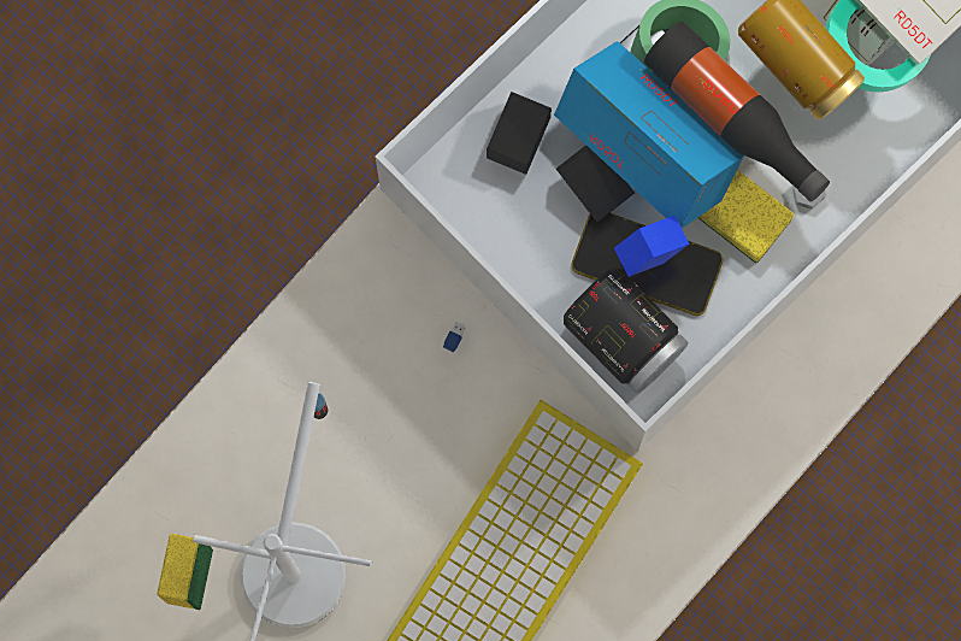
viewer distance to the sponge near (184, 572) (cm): 343
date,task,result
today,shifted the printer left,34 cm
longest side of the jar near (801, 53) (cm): 13
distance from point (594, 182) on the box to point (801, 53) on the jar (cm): 27
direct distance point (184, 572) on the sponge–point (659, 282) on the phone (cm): 62
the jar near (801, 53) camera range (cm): 350
